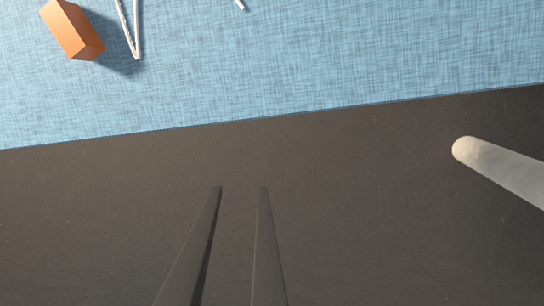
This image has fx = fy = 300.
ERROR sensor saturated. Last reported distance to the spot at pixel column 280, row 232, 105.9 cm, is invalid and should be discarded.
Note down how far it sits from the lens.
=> Roughly 120.2 cm.
